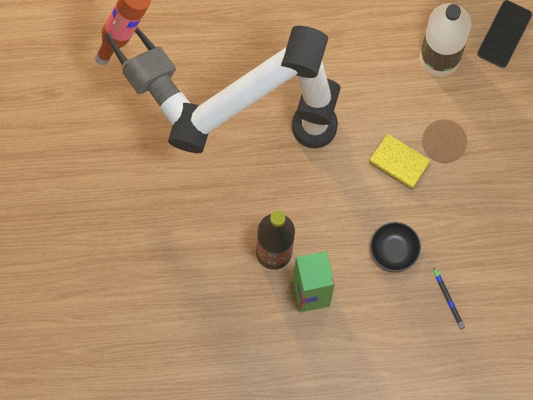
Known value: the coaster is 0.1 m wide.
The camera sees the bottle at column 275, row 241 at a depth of 5.6 m.
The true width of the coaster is 0.1 m.
